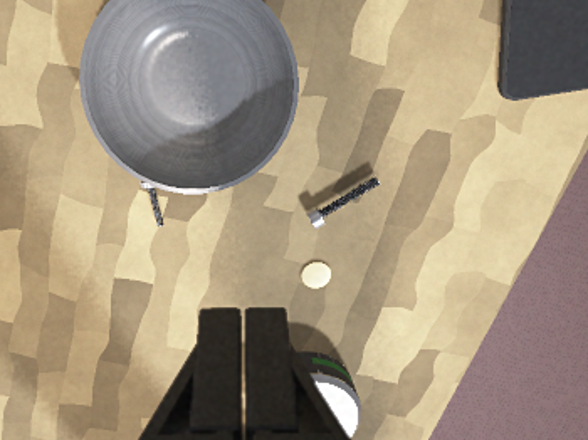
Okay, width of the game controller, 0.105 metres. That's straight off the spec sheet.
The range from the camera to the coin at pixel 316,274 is 0.362 metres.
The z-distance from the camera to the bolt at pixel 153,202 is 0.316 metres.
